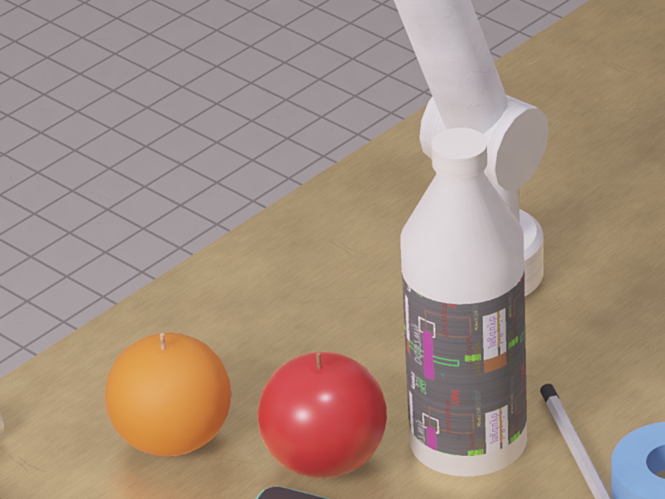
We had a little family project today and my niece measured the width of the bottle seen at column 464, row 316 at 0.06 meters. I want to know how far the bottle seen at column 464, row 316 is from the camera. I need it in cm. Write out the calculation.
Physical span = 6.0 cm (given)
Opposite edges: (403, 304), (524, 299)
Span in pixels = √((524 − 403)² + (304 − 299)²) = 121 px
Focal length ≈ 3090 px
Depth = focal length × physical span ÷ span in pixels = 3090 × 6.0 ÷ 121 = 153.2 cm
